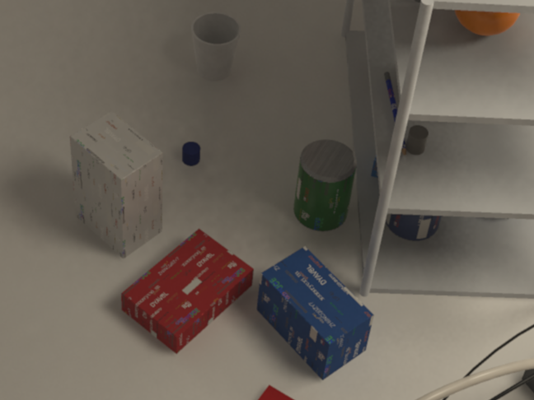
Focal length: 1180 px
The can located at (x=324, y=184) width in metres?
Approx. 0.07 metres.
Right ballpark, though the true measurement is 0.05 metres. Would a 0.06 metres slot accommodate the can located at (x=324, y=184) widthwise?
Yes.
